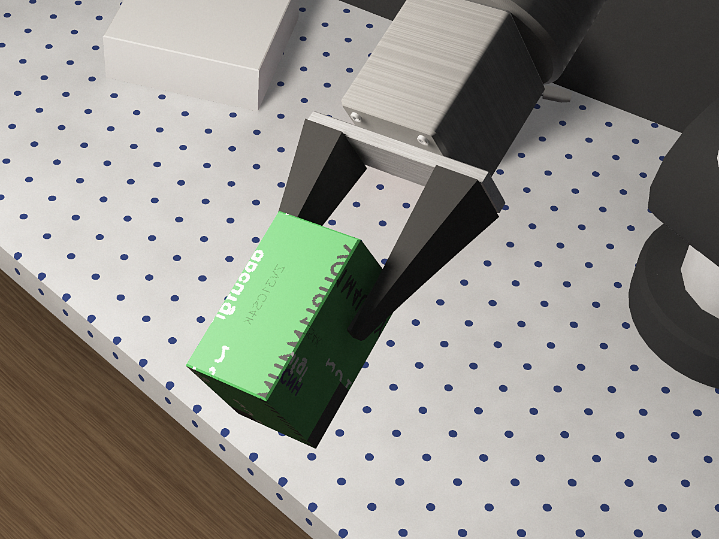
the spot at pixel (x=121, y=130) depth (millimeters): 1030
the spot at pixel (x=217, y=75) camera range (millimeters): 1035
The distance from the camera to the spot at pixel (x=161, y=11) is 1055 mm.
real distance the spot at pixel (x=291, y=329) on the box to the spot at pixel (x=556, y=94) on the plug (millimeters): 567
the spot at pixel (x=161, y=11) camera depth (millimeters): 1055
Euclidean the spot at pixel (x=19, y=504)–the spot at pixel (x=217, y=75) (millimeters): 749
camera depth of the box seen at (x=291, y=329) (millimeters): 558
